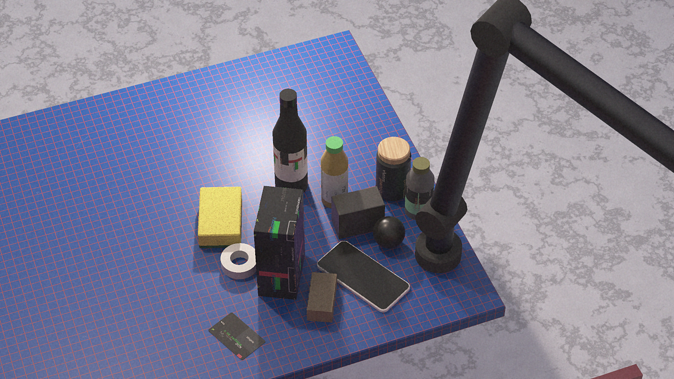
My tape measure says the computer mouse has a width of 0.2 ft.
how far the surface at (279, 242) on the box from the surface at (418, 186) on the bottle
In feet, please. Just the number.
1

